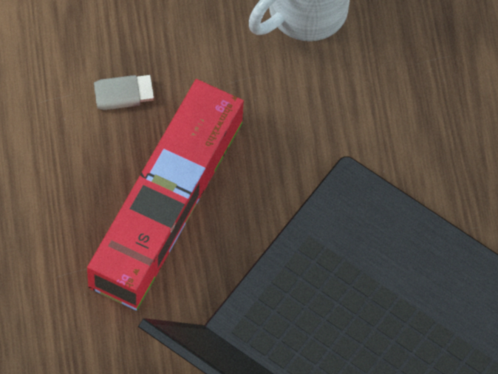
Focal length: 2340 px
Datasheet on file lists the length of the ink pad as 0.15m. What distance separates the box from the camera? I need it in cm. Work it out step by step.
Physical span: about 20.5 cm
Opposite edges: (107, 296), (223, 91)
Apparent span = sqrt((223 - 107)^2 + (296 - 91)^2) = 236 px
Depth = focal length * physical span / apparent span = 2340 * 20.5 / 236 = 203.3 cm
